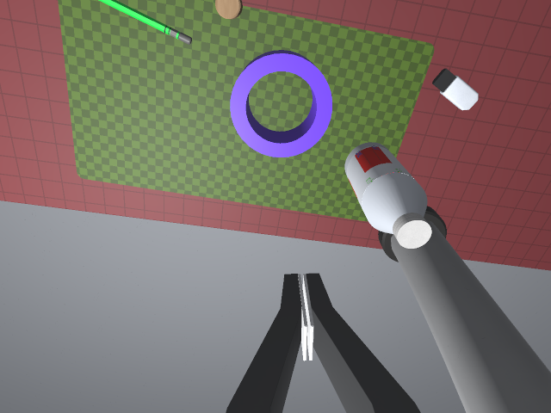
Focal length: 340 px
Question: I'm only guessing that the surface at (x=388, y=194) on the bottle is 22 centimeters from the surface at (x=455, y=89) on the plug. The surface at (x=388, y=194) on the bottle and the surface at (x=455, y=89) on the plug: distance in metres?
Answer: 0.173

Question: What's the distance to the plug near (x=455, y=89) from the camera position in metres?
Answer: 0.395

